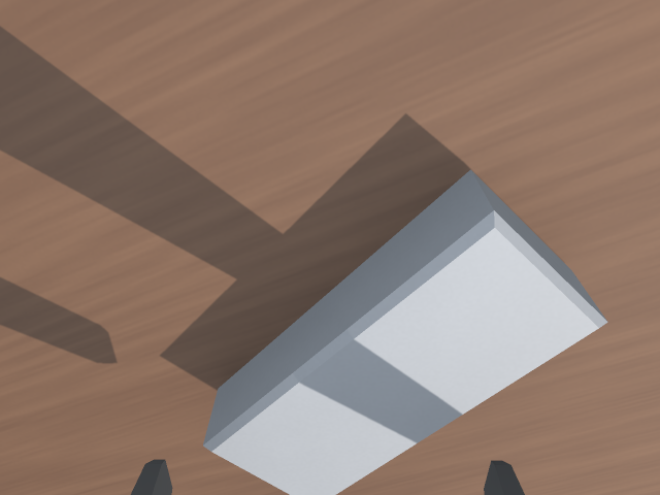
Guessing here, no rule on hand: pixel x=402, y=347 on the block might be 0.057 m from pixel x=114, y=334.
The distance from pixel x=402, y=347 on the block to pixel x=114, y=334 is 0.063 m.
